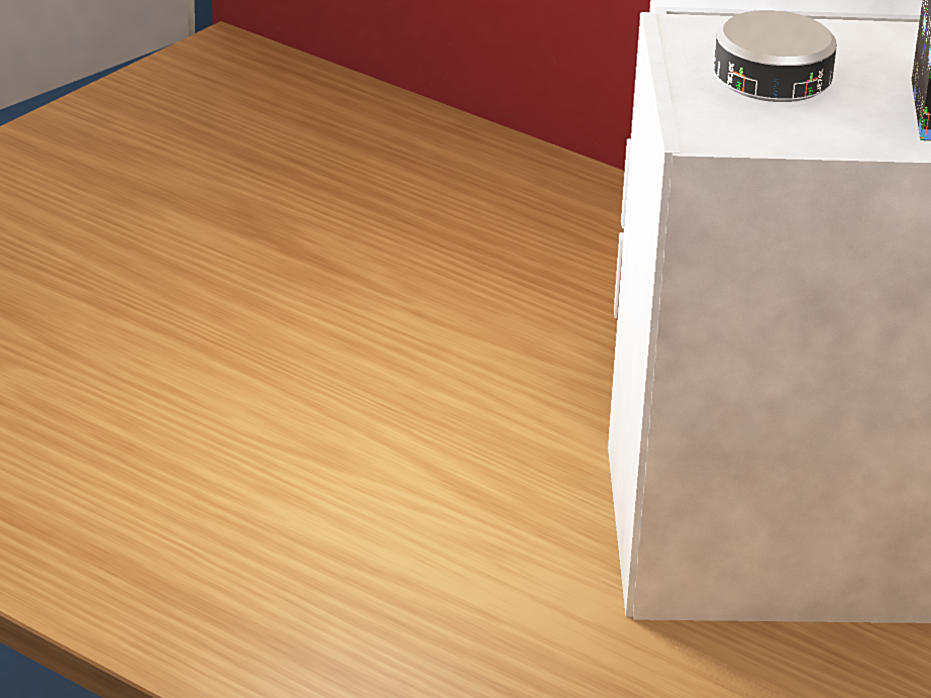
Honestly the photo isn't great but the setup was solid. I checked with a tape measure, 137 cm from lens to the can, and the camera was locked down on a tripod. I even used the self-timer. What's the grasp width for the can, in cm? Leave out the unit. 7
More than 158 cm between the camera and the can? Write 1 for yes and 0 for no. 0
